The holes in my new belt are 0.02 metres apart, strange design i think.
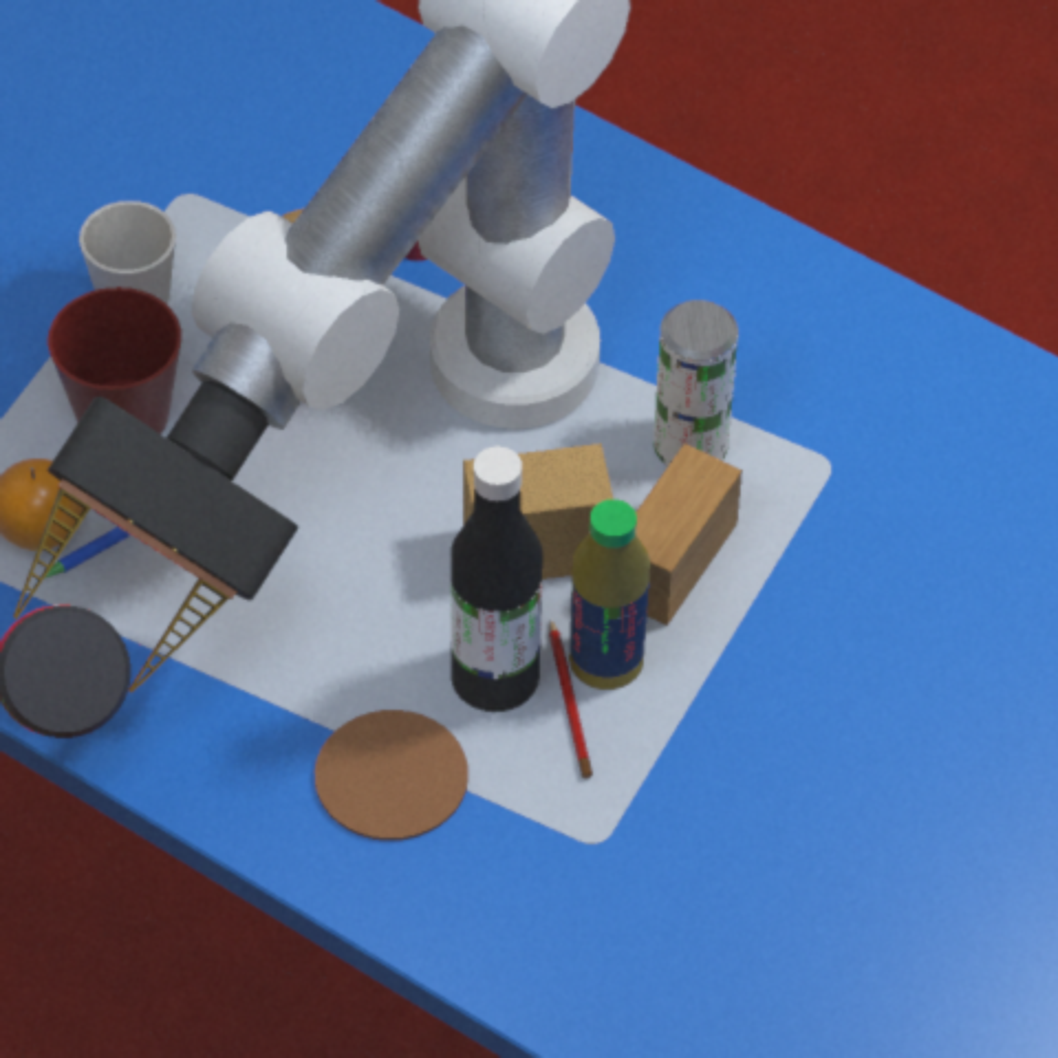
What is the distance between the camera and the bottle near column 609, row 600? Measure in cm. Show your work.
Real size: about 4.9 cm
Endpoints: (571, 592), (646, 595)
Size in the image = sqrt((646 - 571)^2 + (595 - 592)^2) = 75 px
Focal length: about 4010 px
Depth = focal length * real size / size in the image = 4010 * 4.9 / 75 = 262.0 cm
